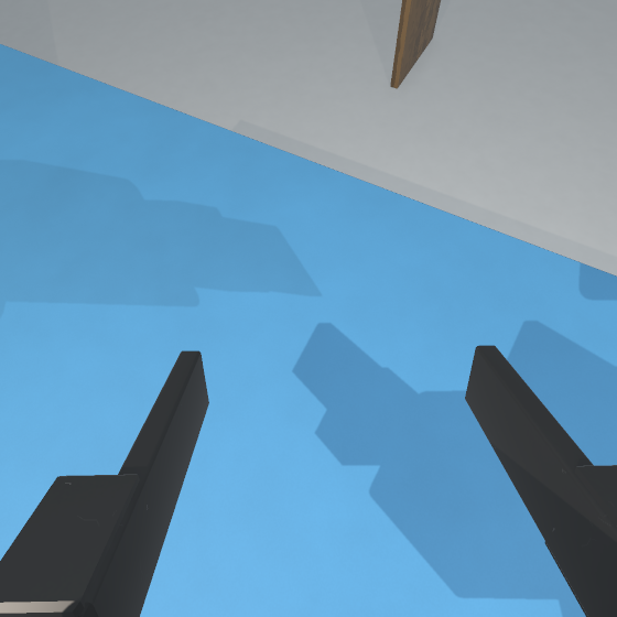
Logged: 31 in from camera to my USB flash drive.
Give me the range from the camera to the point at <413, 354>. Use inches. ~7 in.
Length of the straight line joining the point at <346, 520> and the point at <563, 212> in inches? ~57 in.
